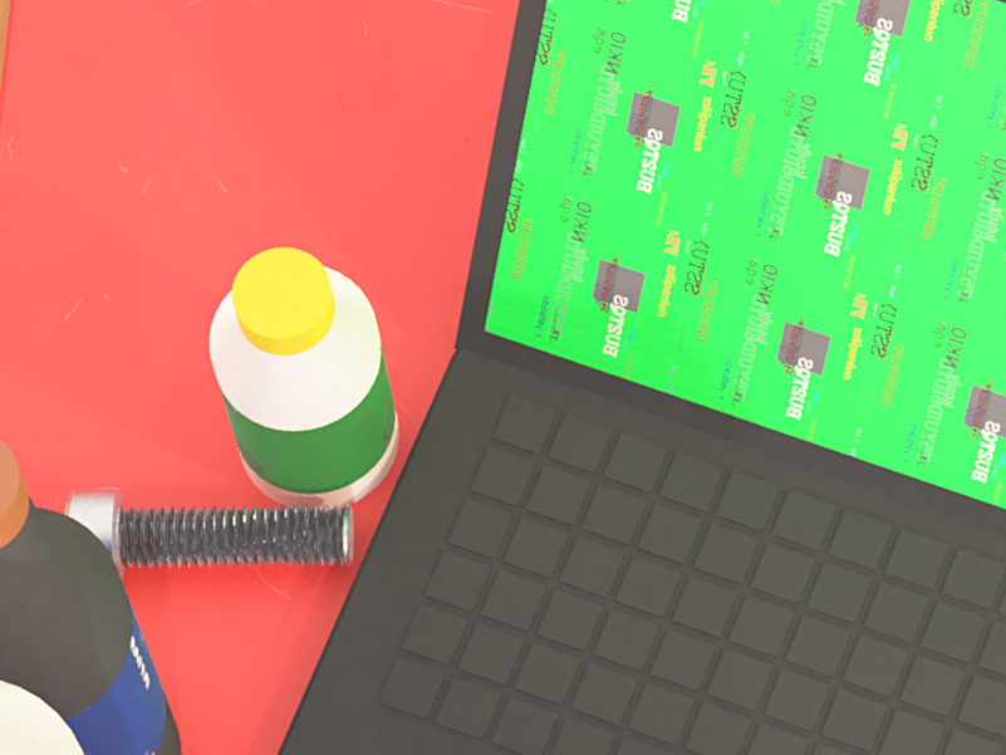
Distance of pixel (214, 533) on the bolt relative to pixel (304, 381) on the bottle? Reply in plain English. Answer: About 0.08 meters, straight-line.
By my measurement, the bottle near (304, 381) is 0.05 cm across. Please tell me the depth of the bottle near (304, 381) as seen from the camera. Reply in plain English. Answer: It's roughly 1.49 meters from the lens.
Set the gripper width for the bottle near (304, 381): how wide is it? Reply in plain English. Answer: I think there's been a mix-up: it looks like 0.05 meters, not 0.05 cm.
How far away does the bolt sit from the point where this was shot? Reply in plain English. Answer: About 1.54 meters.
